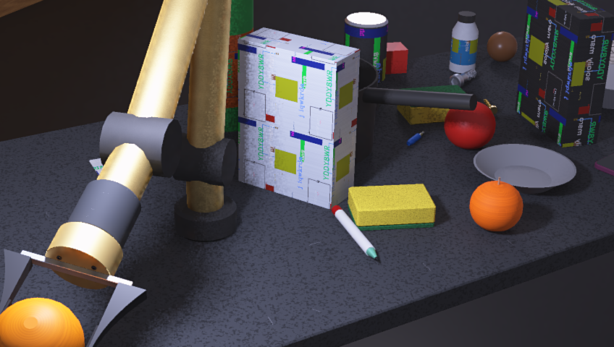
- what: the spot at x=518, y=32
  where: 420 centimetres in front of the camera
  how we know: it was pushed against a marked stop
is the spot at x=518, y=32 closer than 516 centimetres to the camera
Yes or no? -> Yes.
